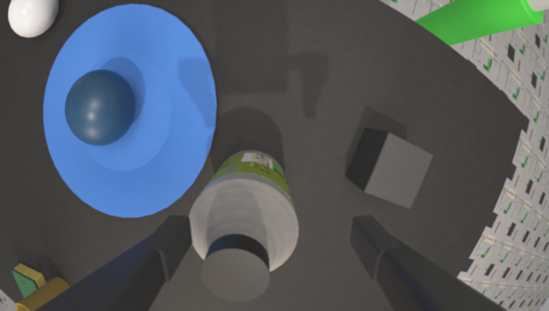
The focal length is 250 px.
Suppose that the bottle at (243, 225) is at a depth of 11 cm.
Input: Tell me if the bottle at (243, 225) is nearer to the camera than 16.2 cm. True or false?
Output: True.
